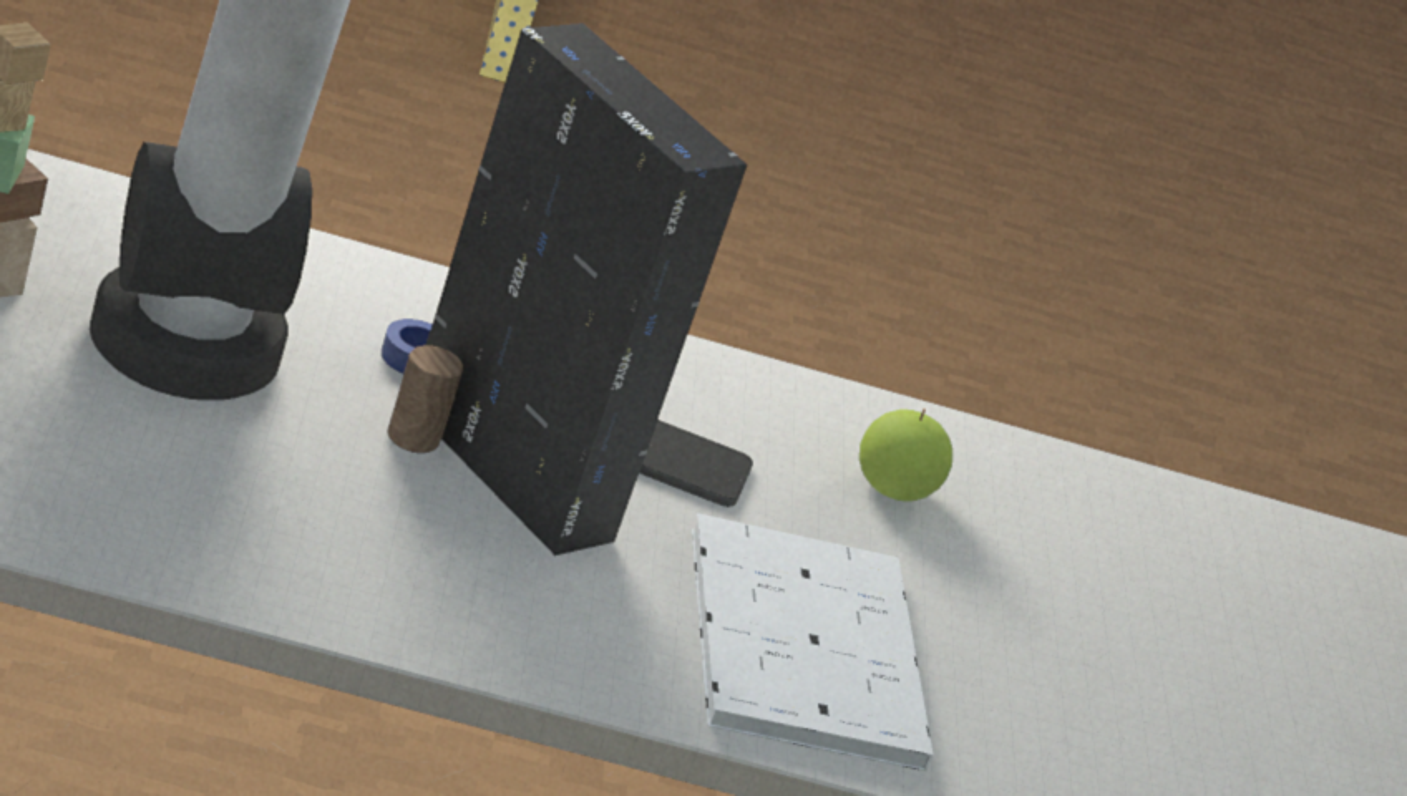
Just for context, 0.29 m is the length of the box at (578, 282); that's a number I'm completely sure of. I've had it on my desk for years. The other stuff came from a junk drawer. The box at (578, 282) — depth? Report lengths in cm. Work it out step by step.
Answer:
True span ≈ 29.0 cm (your figure)
Endpoints: (499, 500), (642, 73)
Apparent span = √((642 - 499)² + (500 - 73)²) = 450 px
Focal length ≈ 3150 px
Distance from the camera = focal length × true span / apparent span = 3150 × 29.0 / 450 = 203.0 cm
